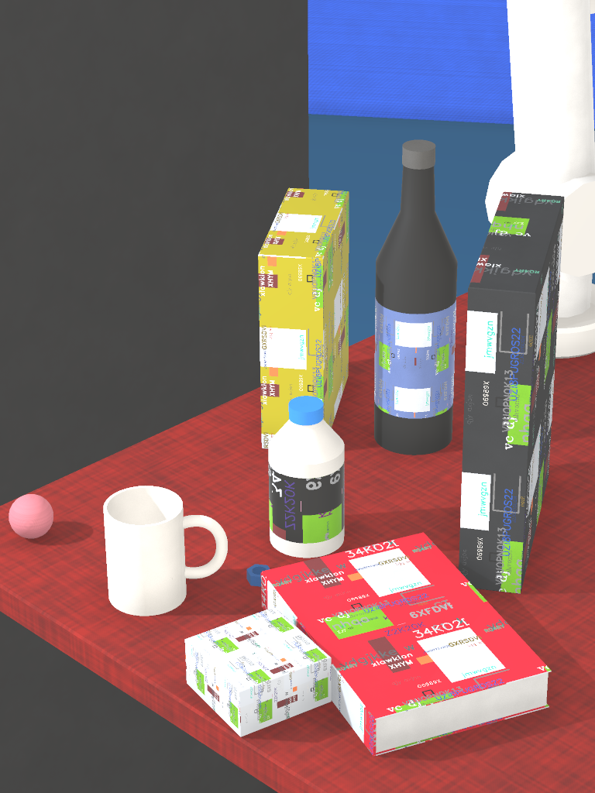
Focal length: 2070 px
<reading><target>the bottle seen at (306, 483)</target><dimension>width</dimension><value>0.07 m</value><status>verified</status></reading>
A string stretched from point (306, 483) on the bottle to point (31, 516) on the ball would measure 0.27 m.
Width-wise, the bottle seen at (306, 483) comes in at 0.07 m.
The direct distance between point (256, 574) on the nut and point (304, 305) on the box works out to 0.29 m.
